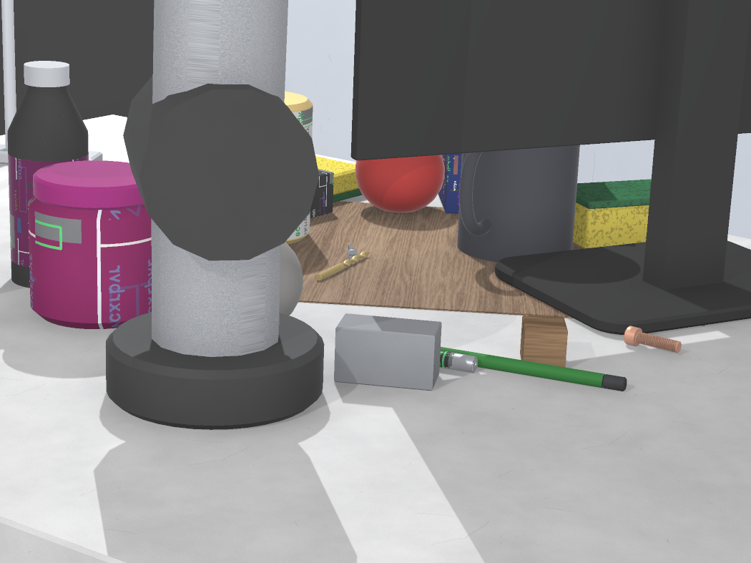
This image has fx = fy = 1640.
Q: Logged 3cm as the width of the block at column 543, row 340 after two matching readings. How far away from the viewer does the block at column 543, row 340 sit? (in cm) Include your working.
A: Real size = 3.0 cm, as given
Edges: (520, 339), (566, 342)
Size in pixels = sqrt((566 - 520)**2 + (342 - 339)**2) = 46 px
Depth = focal length * real size / size in pixels = 1640 * 3.0 / 46 = 107.0 cm
